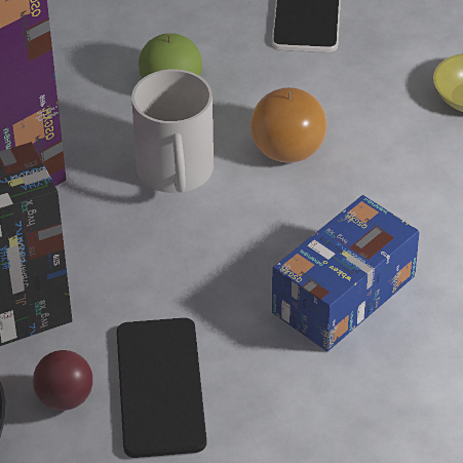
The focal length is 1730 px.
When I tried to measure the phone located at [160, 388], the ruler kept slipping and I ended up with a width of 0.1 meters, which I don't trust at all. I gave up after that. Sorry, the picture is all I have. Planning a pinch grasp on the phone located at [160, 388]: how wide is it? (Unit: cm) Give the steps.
Depth ≈ 164.9 cm
Edge pixels: (120, 390), (200, 384)
Size in the image = √((200 − 120)² + (390 − 384)²) = 80 px
Physical size = depth × size in the image / focal length = 164.9 × 80 / 1730 = 7.6 cm
